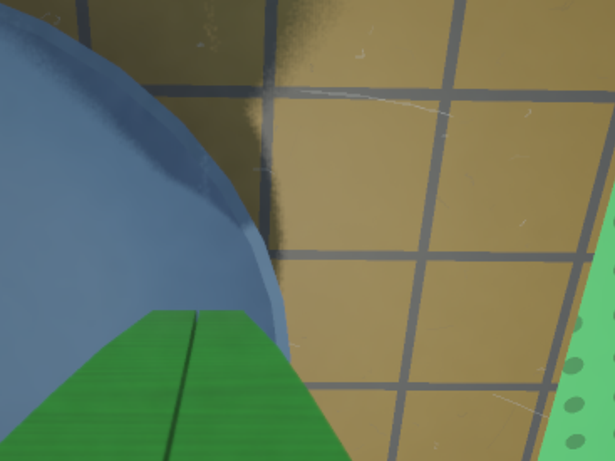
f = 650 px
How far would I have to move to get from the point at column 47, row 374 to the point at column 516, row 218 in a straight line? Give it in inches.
5.9 inches
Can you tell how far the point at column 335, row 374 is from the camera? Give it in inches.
8.3 inches
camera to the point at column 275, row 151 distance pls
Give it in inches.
7.1 inches
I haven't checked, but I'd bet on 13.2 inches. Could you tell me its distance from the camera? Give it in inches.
7.1 inches
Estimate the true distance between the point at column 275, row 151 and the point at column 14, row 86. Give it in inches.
2.7 inches
